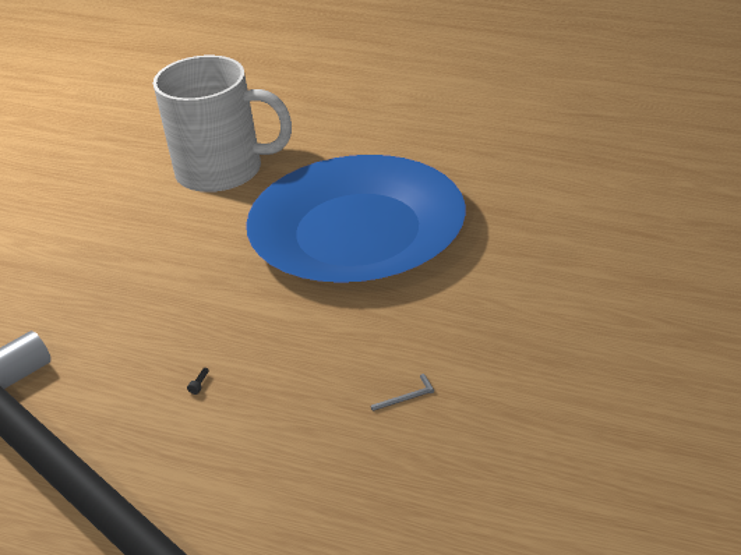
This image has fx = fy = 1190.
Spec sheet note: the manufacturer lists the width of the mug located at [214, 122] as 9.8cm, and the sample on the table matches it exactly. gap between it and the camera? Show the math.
Real size ~ 9.8 cm (given)
Endpoints: (164, 134), (284, 105)
Size in the image = sqrt((284 - 164)**2 + (134 - 105)**2) = 123 px
Distance = focal length * real size / size in the image = 1190 * 9.8 / 123 = 94.8 cm
